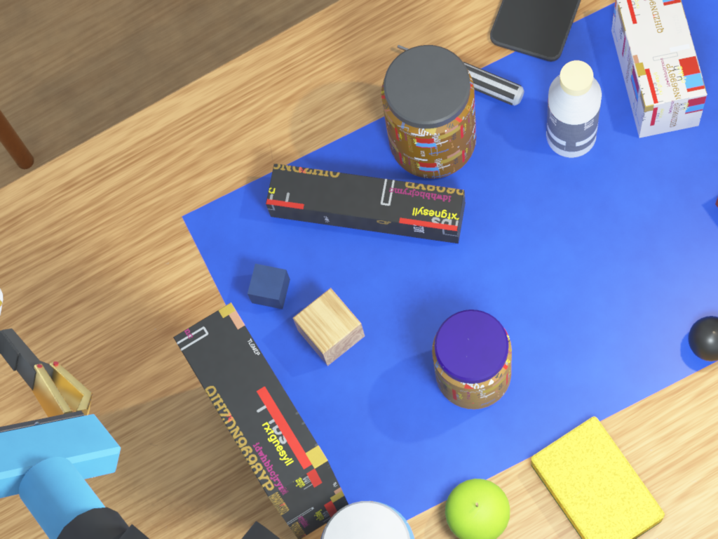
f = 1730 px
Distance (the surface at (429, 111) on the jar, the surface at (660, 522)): 0.43 m
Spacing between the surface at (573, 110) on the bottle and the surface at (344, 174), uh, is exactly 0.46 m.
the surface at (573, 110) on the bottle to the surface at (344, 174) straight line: 0.46 m
